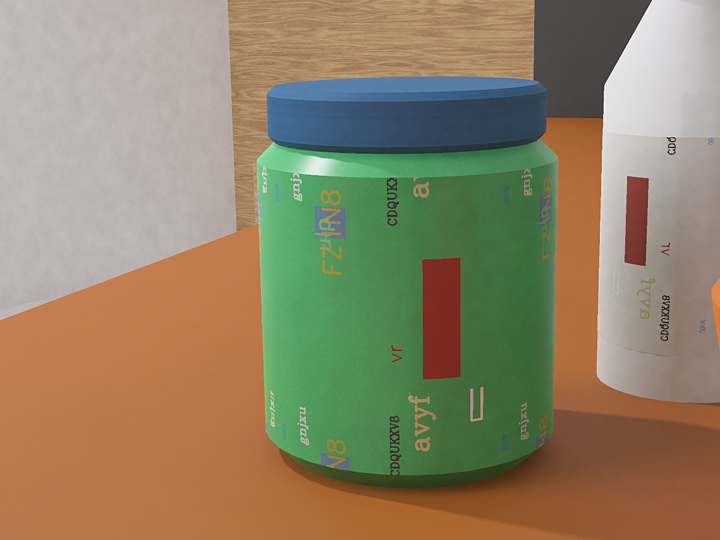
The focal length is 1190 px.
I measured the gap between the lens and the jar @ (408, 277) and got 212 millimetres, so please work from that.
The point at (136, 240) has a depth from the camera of 3073 millimetres.
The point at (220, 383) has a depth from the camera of 291 millimetres.
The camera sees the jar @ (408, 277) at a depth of 212 millimetres.
